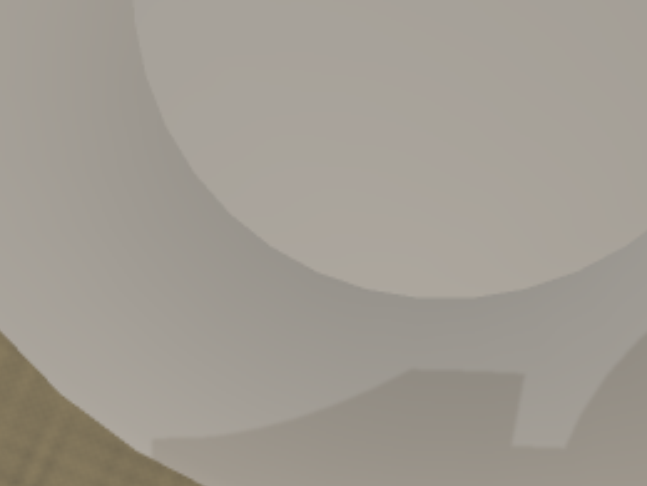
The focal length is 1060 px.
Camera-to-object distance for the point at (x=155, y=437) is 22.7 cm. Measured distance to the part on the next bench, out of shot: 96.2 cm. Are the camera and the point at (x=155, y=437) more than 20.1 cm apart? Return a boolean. True
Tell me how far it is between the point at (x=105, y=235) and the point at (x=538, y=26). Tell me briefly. 9.9 cm
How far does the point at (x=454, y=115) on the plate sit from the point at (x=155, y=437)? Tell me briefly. Straight line: 9.4 cm.
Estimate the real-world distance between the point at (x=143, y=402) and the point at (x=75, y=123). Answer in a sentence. It comes to 6.1 cm.
